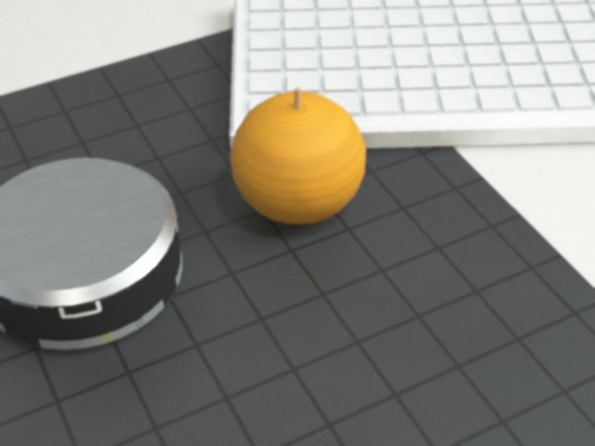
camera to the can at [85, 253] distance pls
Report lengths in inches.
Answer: Approx. 14.6 in
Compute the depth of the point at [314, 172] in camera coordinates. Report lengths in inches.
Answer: Approx. 15.5 in
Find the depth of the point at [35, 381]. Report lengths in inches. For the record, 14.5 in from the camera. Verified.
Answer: 14.5 in
